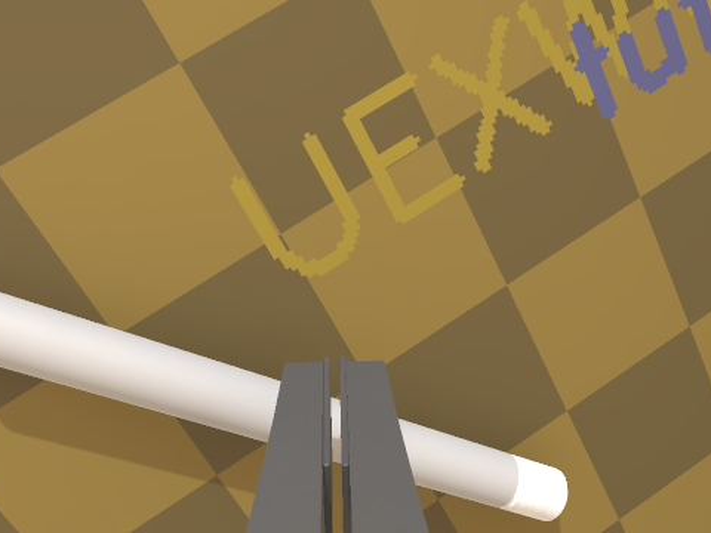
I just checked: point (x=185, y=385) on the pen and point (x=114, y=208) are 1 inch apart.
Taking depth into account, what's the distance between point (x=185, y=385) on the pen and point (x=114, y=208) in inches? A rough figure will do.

Straight line: 1 inch.

